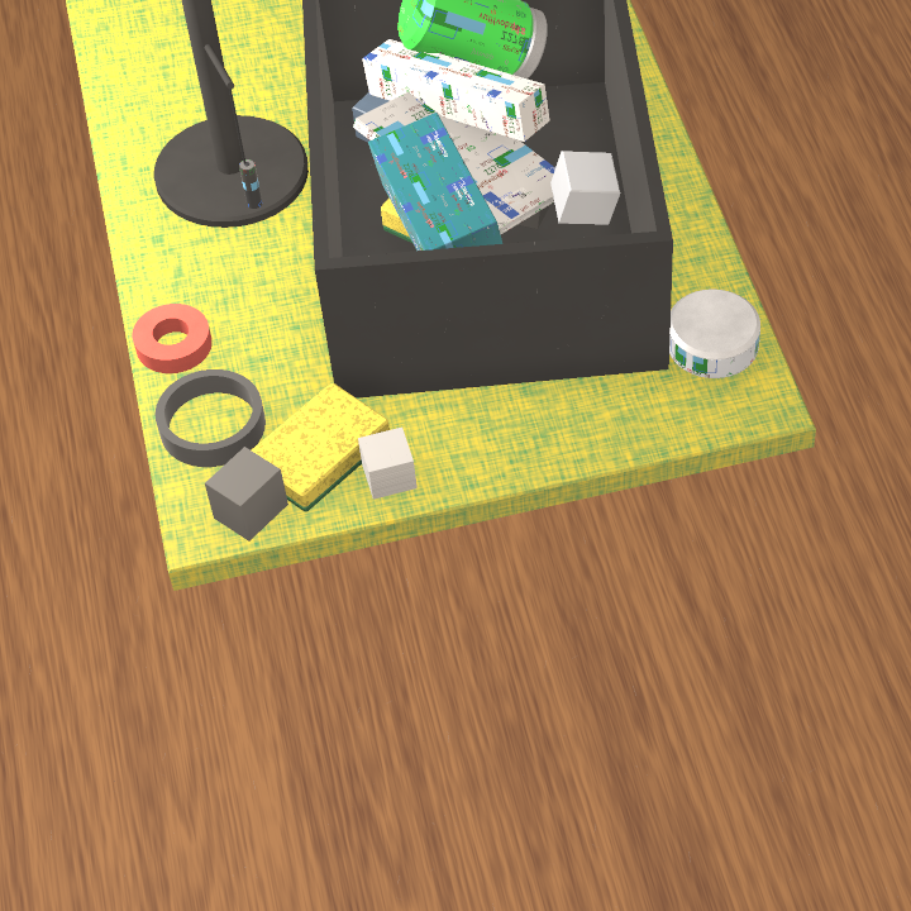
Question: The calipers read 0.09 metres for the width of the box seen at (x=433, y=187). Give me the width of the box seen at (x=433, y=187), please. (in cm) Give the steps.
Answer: Actual span = 9.0 cm (as stated)
No estimate is needed, so the answer is 9.0 cm.
